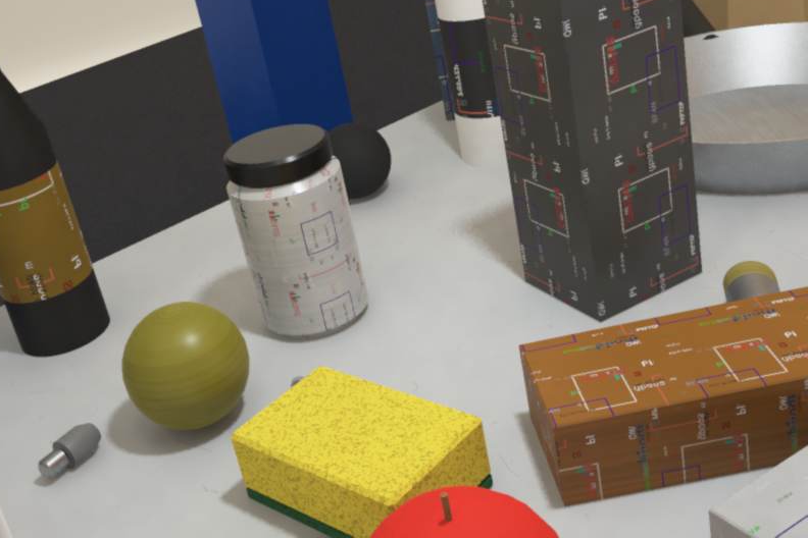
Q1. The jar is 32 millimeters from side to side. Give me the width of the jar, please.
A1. 32 millimeters, as you mentioned.

